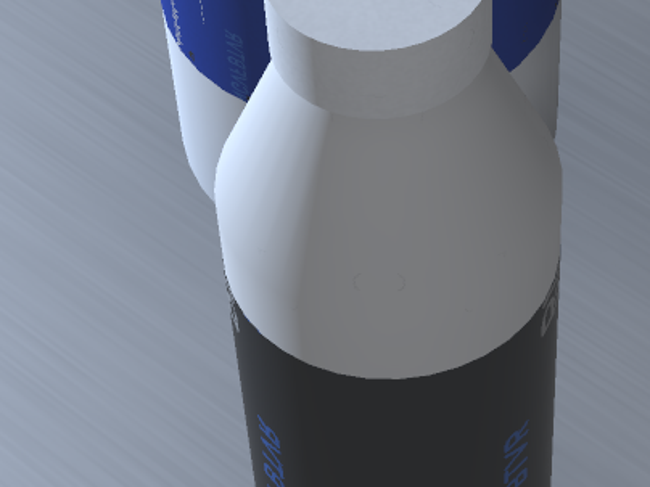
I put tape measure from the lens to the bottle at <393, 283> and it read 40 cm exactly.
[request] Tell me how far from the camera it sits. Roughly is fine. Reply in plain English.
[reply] Along the camera's viewing axis, the bottle at <393, 283> is 40 cm out.
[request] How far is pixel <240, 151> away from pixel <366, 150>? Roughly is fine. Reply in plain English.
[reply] The direct distance between pixel <240, 151> and pixel <366, 150> works out to 3 cm.
